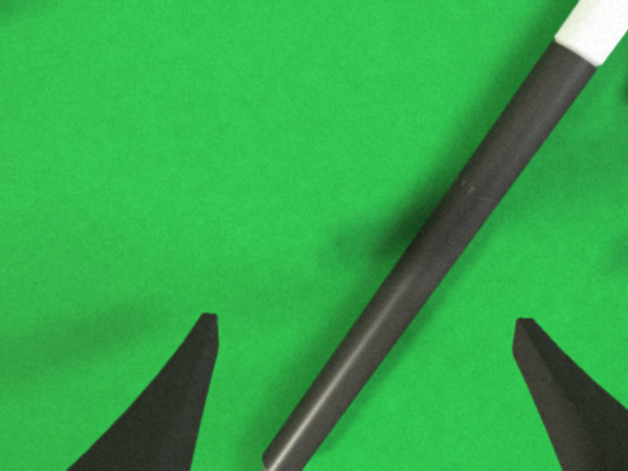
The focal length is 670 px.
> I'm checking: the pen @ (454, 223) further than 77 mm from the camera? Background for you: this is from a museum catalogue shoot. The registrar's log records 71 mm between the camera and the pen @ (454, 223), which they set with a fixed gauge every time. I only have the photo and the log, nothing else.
No.
